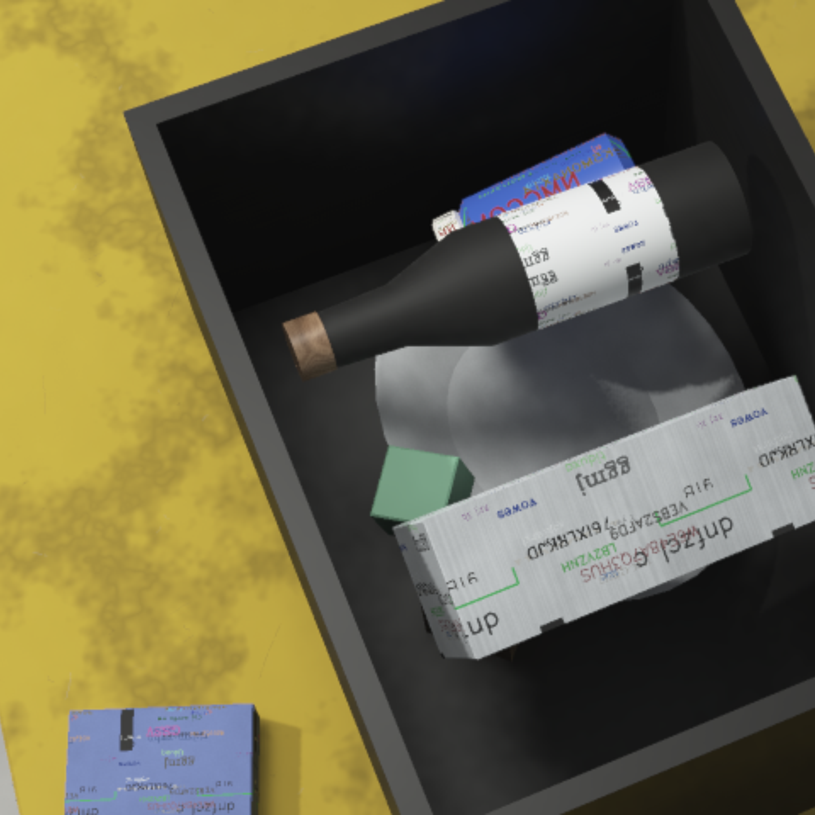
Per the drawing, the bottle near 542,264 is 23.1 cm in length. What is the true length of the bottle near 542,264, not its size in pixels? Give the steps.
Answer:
Actual span = 23.1 cm (as stated)
No estimate is needed, so the answer is 23.1 cm.
